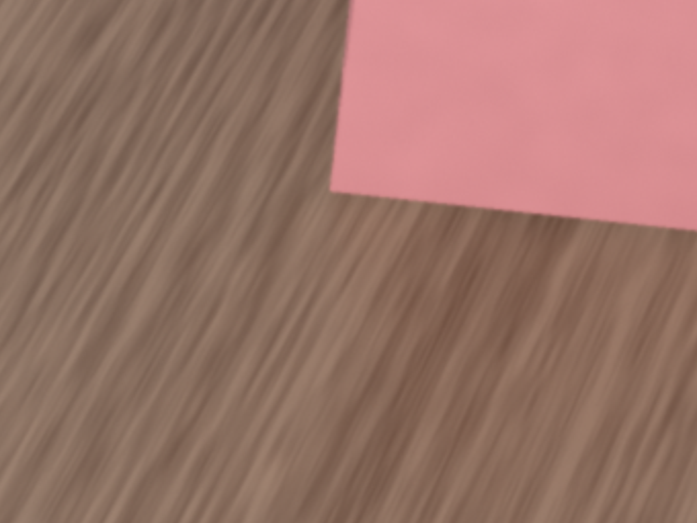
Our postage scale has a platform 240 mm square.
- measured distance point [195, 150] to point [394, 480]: 57 mm
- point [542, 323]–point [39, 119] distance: 75 mm
